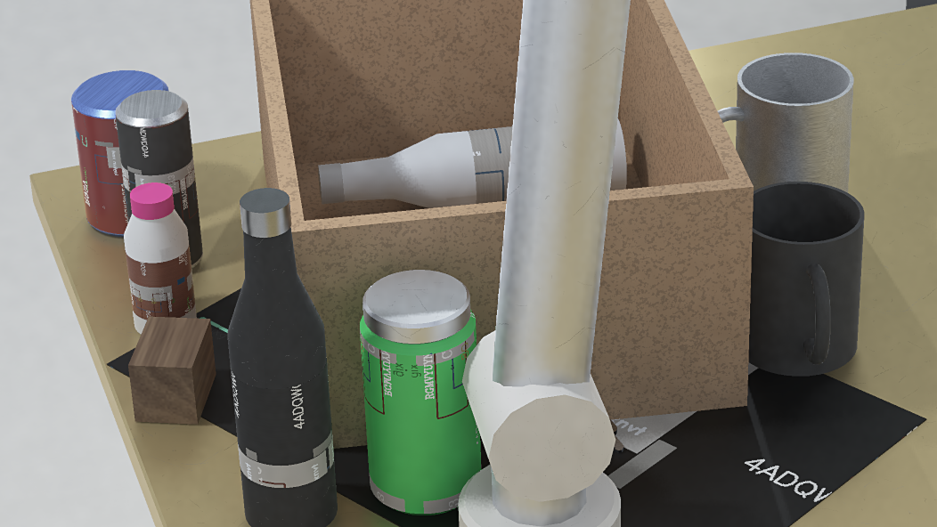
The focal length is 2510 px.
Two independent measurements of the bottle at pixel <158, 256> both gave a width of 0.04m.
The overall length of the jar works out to 0.14m.
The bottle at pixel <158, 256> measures 0.04m across.
